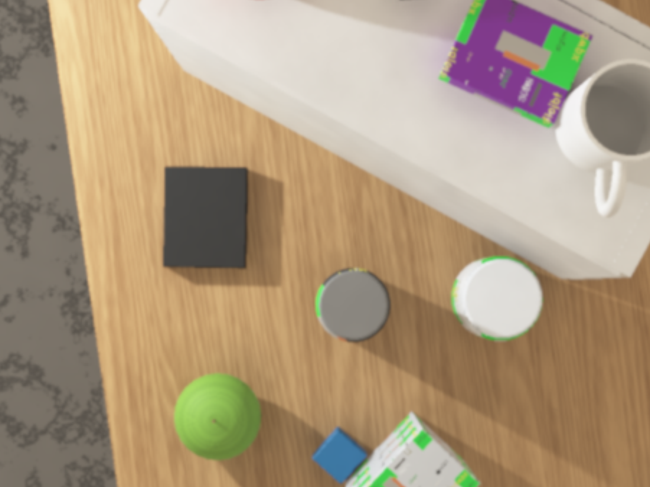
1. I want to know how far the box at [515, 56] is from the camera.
Estimated at 1051 millimeters.
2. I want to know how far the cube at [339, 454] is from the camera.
1306 millimeters.
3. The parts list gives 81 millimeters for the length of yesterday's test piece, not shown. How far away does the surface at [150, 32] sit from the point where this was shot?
Looks like 1356 millimeters.
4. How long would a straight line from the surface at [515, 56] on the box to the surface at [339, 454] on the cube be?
Roughly 437 millimeters in a straight line.
